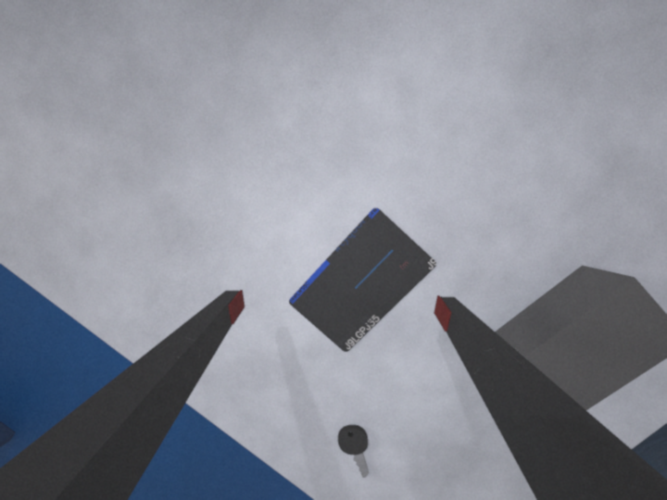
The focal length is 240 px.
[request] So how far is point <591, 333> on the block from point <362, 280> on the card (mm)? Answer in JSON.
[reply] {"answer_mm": 121}
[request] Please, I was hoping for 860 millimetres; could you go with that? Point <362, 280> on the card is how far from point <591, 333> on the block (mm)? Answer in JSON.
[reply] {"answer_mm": 121}
